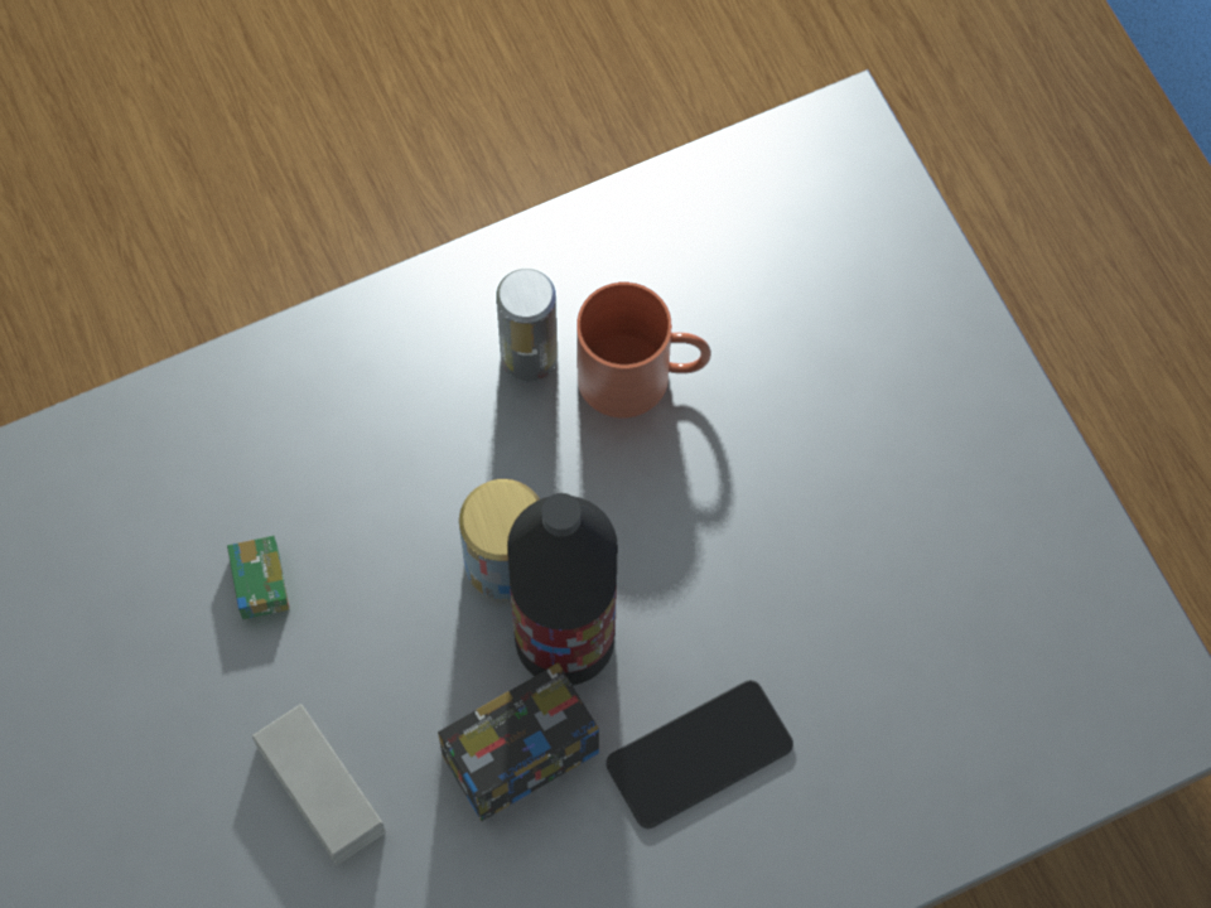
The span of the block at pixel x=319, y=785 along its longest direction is 13 cm.
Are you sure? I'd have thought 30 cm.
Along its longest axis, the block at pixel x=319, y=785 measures 13 cm.
